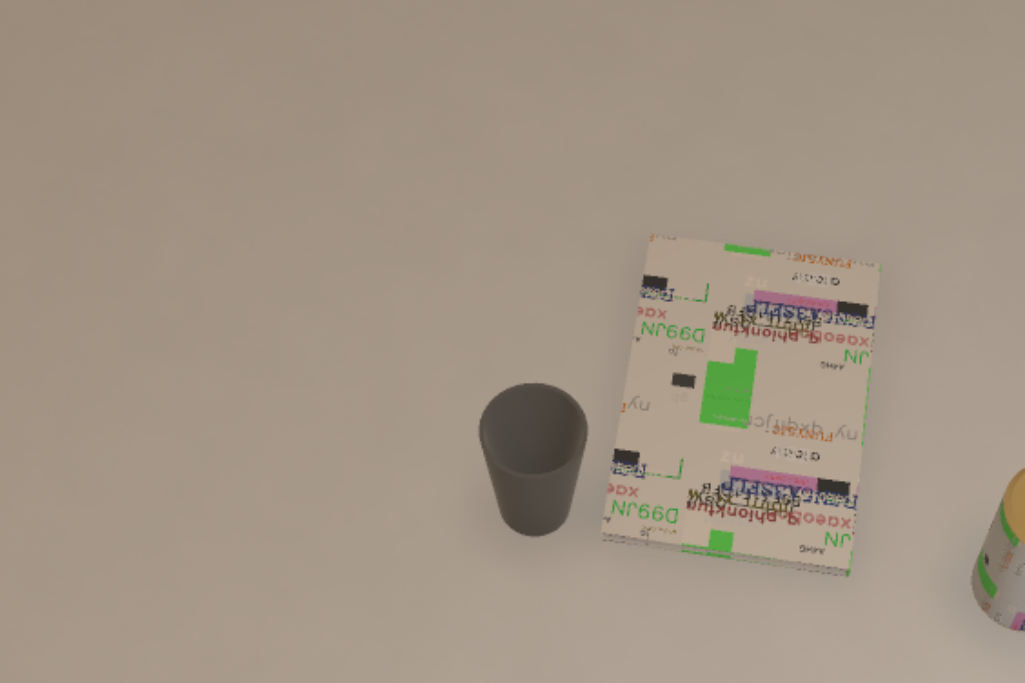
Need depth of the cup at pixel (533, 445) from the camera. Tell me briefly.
Roughly 1.39 meters from the viewpoint.
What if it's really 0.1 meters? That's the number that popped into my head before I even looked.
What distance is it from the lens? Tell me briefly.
Estimated at 1.39 meters.
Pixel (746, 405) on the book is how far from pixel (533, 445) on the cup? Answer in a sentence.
I get 0.16 meters.
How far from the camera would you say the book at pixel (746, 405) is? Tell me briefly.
Roughly 1.43 meters.
